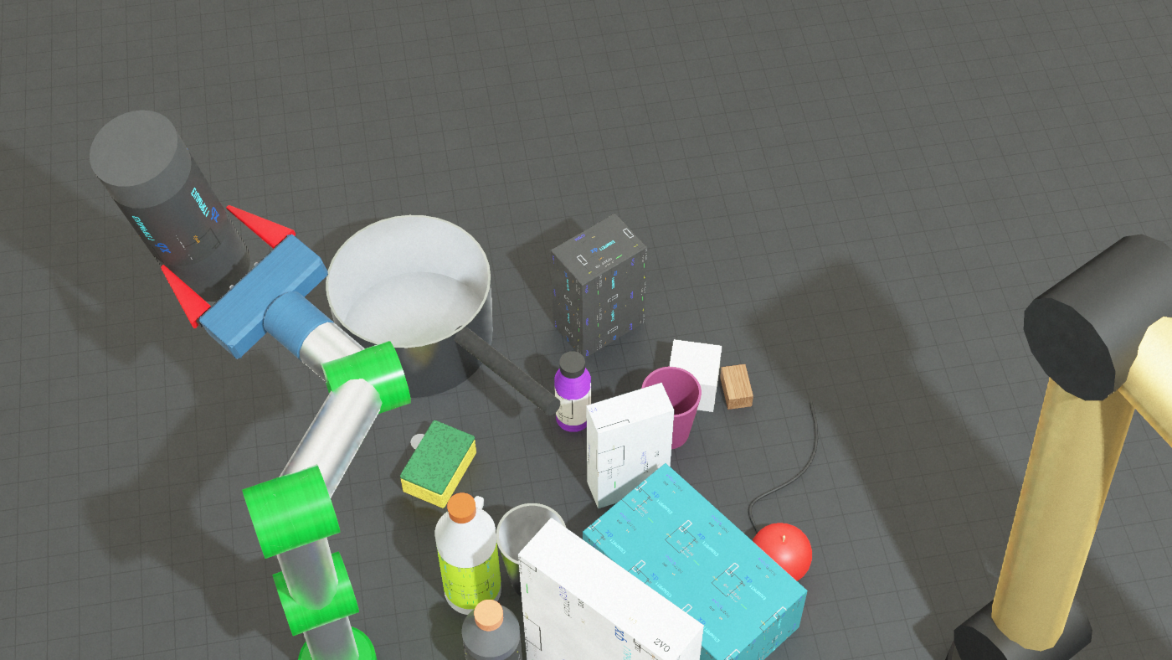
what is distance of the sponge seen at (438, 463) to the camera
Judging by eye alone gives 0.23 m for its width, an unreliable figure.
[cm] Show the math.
Physical size: about 6.4 cm
Endpoints: (415, 450), (461, 477)
Size in the image = sqrt((461 - 415)^2 + (477 - 450)^2) = 53 px
Focal length: about 1700 px
Distance = focal length * physical size / size in the image = 1700 * 6.4 / 53 = 205.3 cm
